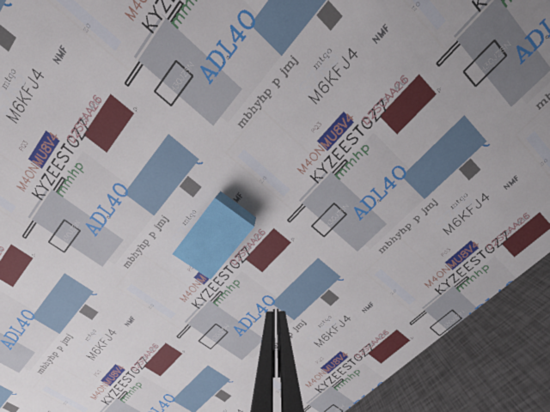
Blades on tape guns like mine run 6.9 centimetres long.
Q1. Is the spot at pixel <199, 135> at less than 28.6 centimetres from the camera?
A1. yes

